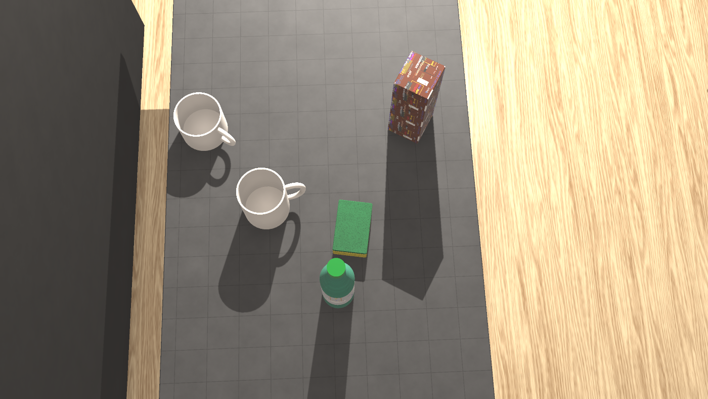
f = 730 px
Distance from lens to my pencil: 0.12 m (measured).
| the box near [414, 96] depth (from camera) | 1.3 m. |
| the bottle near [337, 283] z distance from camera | 1.2 m. |
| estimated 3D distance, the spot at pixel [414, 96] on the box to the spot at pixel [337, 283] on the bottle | 0.4 m. |
